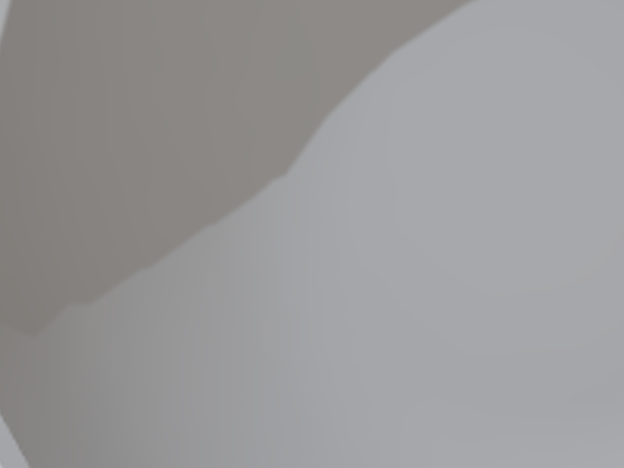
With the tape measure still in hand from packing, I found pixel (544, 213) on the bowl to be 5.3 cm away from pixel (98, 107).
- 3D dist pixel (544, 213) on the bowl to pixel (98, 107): 5.3 cm
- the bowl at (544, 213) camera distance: 12.7 cm
